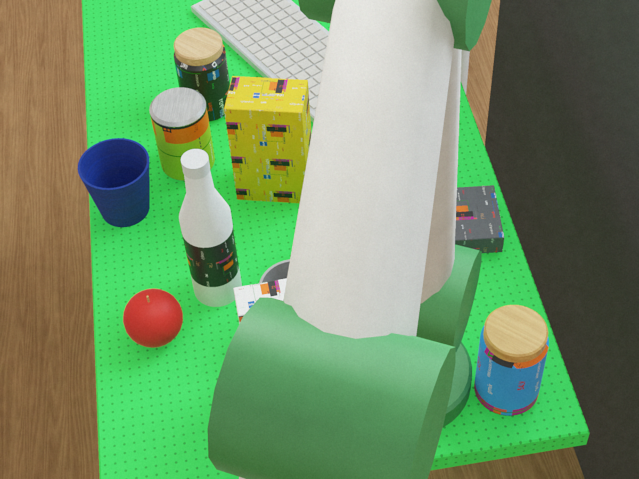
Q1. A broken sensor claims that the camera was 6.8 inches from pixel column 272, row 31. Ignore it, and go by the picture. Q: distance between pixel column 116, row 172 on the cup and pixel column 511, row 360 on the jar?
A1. approx. 23.6 inches

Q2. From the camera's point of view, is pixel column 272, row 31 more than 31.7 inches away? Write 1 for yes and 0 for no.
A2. 1

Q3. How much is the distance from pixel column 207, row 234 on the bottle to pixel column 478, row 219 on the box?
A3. approx. 14.1 inches

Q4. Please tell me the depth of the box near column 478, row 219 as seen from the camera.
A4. approx. 55 inches

